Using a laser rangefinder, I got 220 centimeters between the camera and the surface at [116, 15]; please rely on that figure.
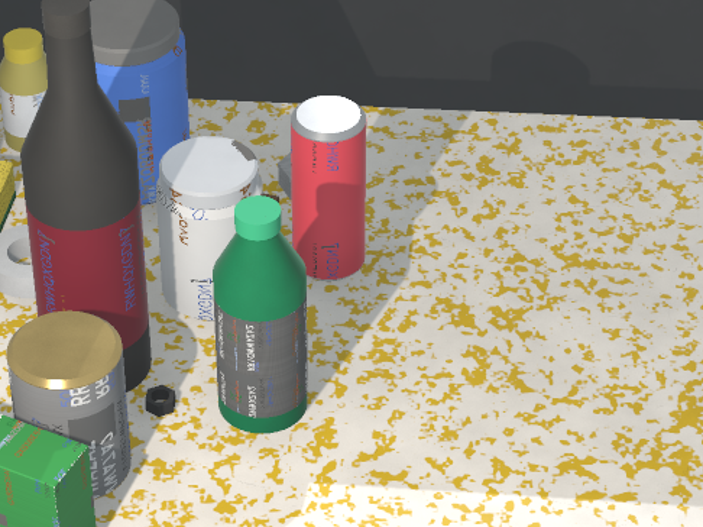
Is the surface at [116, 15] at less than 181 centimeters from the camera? No
